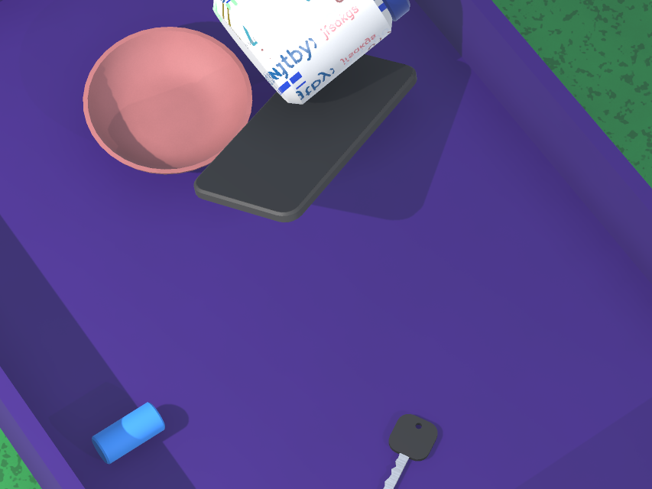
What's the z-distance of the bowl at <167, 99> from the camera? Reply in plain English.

Its depth is about 1.57 m.

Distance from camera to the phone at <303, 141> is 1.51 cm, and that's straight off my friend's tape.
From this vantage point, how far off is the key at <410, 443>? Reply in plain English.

I'd say 1.46 m.

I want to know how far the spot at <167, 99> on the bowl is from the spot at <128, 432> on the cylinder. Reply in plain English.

Somewhere around 0.24 m.

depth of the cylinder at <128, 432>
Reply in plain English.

The depth is 1.45 m.

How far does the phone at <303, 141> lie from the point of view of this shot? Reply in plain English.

About 1.51 m, going by the photo. Is 1.51 cm a typo?

